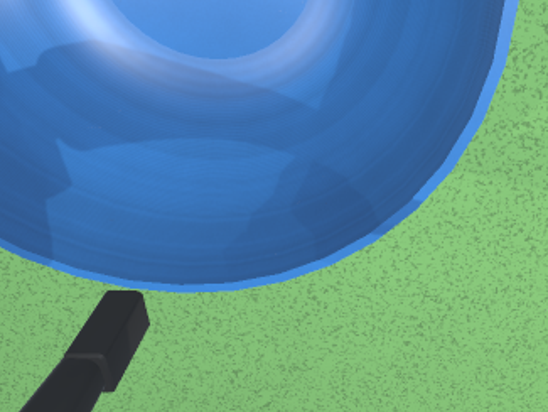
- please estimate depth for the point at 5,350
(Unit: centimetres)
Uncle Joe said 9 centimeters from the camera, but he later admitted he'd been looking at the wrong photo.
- 29.6 centimetres
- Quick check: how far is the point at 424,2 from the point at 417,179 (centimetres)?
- 5 centimetres
